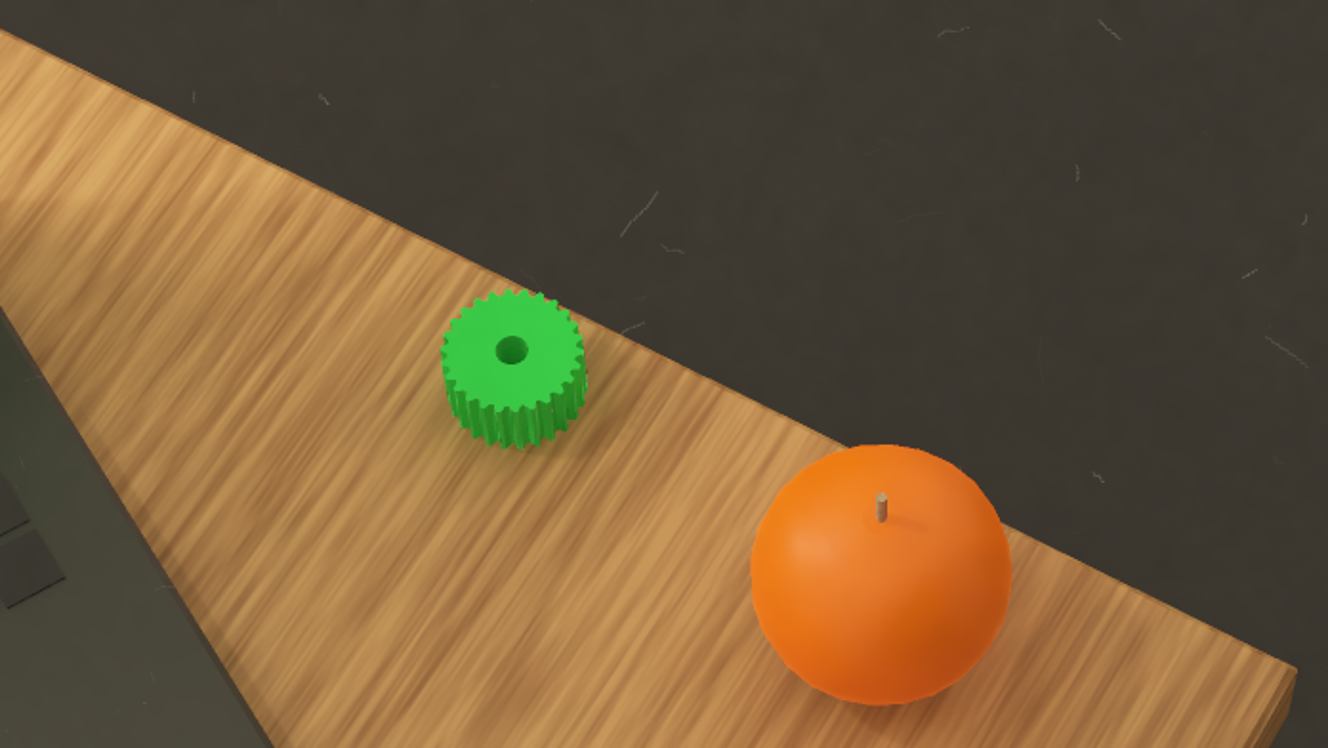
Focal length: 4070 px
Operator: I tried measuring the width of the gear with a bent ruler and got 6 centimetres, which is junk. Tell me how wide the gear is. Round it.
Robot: Close to 4 centimetres.
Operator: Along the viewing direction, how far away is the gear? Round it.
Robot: About 101 centimetres from the camera.
